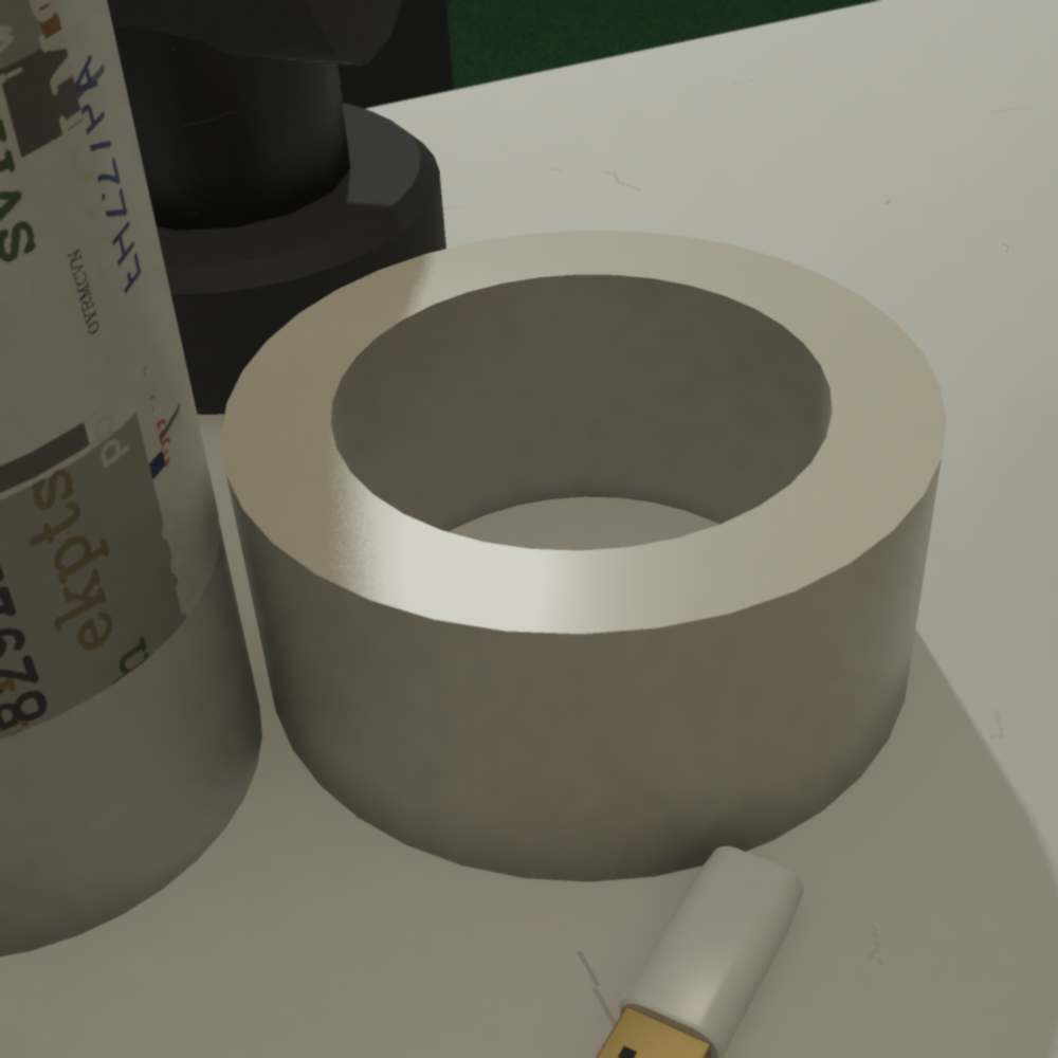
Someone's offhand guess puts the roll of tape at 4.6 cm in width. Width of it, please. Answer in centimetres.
10.1 cm or so.
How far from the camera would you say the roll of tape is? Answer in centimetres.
18.9 cm.
